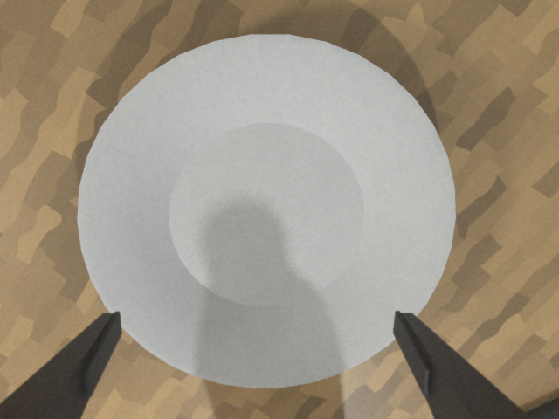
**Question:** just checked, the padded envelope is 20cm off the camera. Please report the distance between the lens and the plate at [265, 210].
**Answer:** Approximately 19.7cm.

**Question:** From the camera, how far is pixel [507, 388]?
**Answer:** I'd estimate 24.1cm.

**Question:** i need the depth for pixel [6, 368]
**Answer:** Its depth is about 21.9cm.

